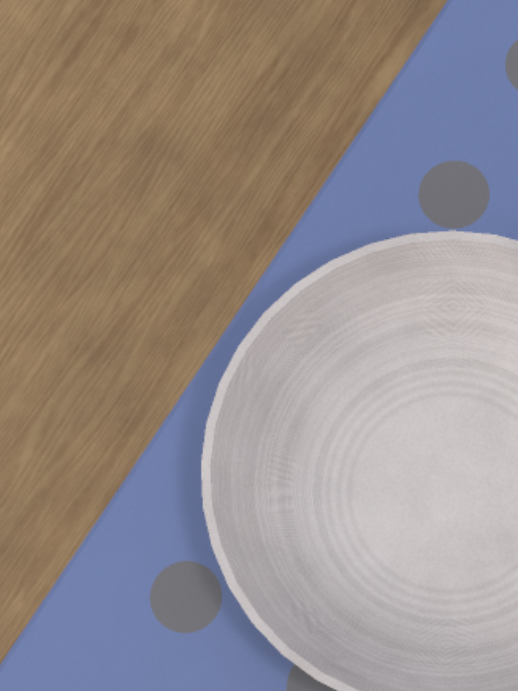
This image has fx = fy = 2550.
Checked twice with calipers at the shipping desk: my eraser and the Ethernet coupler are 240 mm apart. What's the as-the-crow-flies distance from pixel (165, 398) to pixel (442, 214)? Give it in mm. 918 millimetres.
